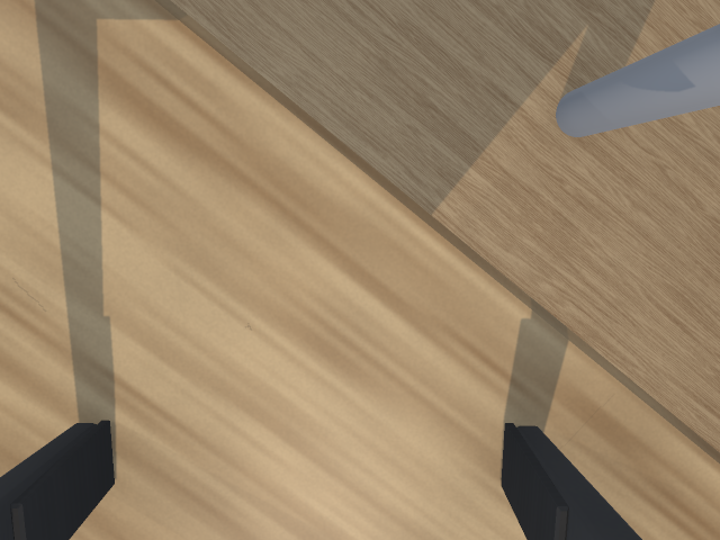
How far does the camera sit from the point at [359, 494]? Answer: around 112 millimeters
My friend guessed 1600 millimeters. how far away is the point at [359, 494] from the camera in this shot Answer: around 112 millimeters
